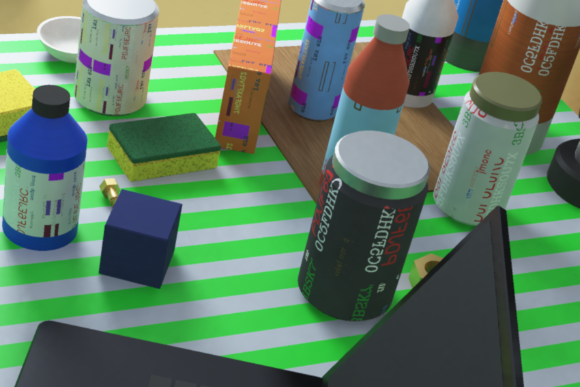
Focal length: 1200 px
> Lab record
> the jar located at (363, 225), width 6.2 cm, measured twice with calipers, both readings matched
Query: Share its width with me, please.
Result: 6.2 cm.
